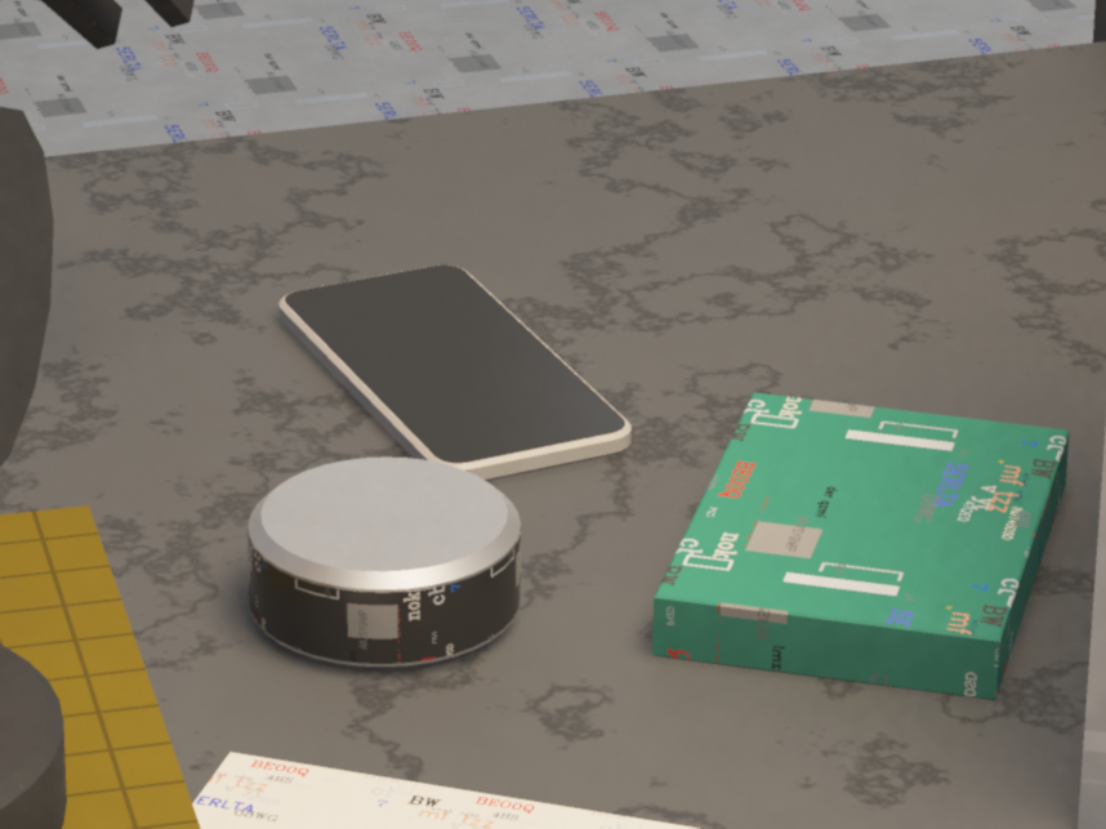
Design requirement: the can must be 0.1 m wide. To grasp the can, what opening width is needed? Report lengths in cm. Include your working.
Distance from the camera ≈ 139.4 cm
Edges: (249, 564), (520, 564)
Size in the image = 520 - 249 = 271 px
Focal length ≈ 4490 px
Real size = distance from the camera * size in the image / focal length = 139.4 * 271 / 4490 = 8.4 cm
